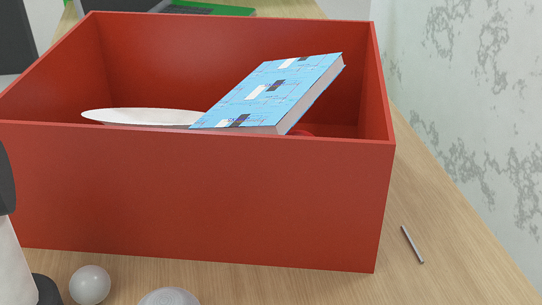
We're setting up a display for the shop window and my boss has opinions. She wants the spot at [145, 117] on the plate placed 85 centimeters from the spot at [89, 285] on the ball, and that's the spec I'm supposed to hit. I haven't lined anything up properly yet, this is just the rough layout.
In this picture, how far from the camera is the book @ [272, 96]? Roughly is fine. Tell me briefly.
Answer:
Approximately 57 centimeters.
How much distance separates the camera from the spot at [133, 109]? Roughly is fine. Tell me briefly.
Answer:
Close to 72 centimeters.
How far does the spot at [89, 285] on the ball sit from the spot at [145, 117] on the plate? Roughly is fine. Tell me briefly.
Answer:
I'd say 28 centimeters.
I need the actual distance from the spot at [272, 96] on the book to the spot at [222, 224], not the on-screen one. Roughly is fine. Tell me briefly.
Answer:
Straight line: 15 centimeters.
